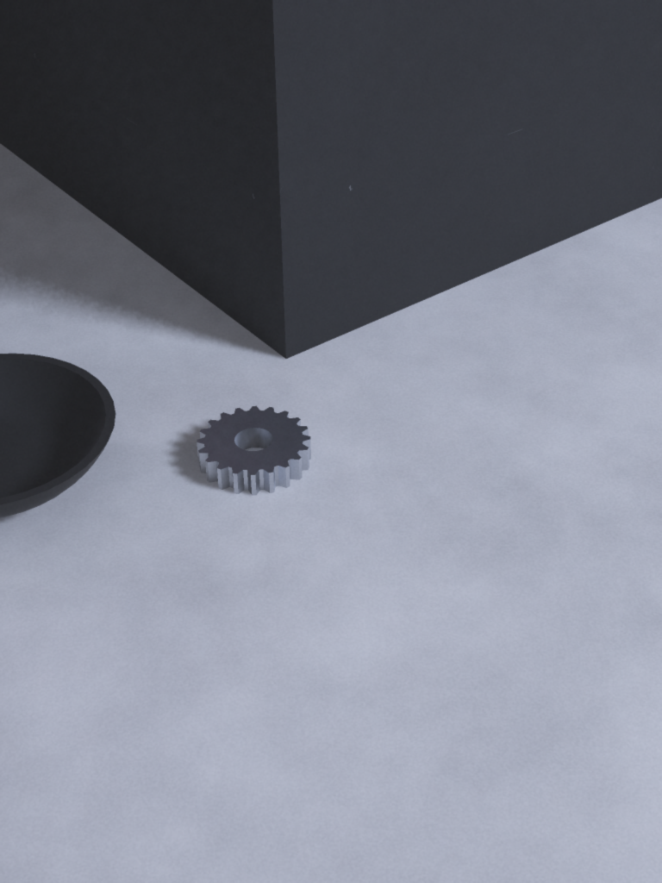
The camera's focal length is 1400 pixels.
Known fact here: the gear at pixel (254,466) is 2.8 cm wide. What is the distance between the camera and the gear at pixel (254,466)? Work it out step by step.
Real span = 2.8 cm (your figure)
Edges: (198, 456), (310, 444)
Span in the image = √((310 - 198)² + (456 - 444)²) = 113 px
Depth = focal length · real span / span in the image = 1400 · 2.8 / 113 = 34.7 cm
